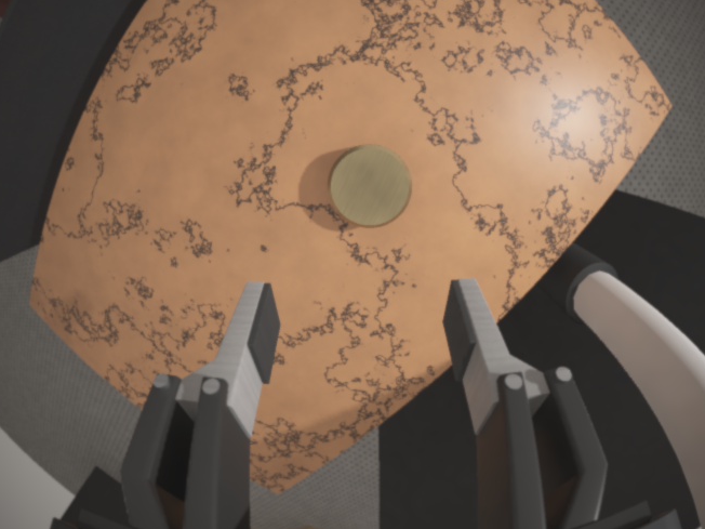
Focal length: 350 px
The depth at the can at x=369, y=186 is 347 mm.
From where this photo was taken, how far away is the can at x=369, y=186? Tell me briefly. 347 mm.
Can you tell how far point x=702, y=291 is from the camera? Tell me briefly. That's 376 mm.
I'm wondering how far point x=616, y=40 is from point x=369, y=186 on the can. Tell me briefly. I get 390 mm.
